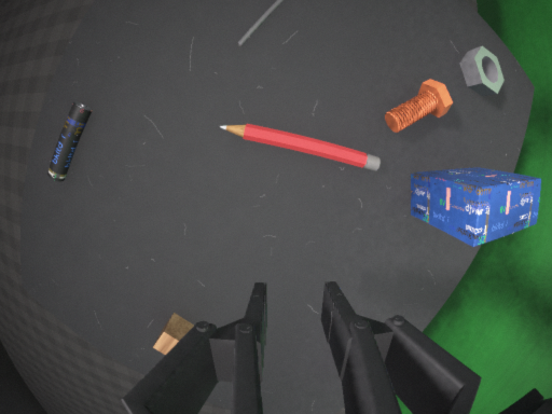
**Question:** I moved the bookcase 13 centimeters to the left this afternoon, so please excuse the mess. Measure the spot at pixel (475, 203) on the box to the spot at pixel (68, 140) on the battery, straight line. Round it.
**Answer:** 27 centimeters.

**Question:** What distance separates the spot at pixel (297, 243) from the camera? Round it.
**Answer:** 18 centimeters.

